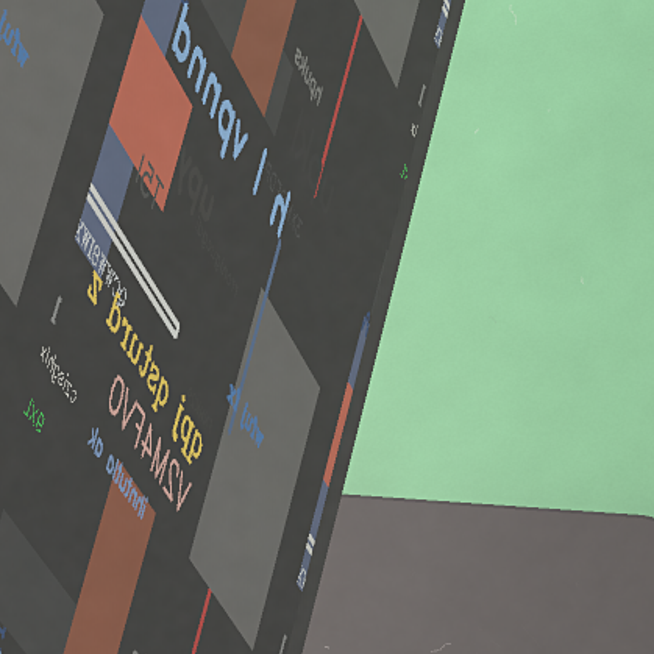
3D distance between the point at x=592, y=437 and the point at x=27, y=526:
30.5 centimeters.
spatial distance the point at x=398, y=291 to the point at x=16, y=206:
34.1 centimeters.
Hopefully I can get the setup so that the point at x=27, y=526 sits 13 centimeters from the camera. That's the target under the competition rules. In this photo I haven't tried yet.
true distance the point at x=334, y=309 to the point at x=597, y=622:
12.8 centimeters.
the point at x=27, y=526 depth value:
82.6 centimeters.
